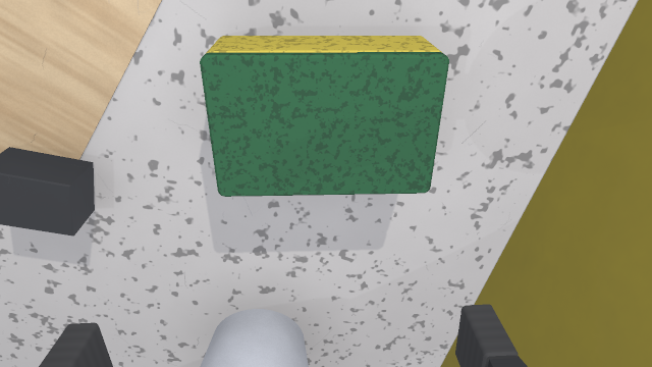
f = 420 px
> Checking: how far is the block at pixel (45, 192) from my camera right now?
7.5 inches, roughly.
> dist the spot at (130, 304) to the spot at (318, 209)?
Roughly 5.3 inches.
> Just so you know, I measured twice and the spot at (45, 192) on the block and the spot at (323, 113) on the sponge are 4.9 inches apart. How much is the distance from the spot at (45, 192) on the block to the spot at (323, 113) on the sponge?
From what you told me, 4.9 inches.
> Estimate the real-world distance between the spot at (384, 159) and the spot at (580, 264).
It comes to 16.6 inches.
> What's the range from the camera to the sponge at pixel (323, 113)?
6 inches.
